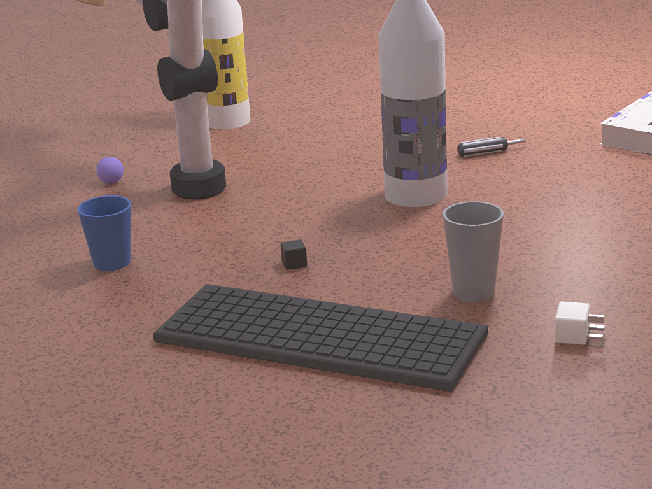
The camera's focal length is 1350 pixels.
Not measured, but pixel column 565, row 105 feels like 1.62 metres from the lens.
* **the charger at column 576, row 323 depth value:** 1.48 metres
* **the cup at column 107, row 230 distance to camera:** 1.7 metres
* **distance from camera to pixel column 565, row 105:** 2.2 metres
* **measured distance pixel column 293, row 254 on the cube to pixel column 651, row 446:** 0.56 metres
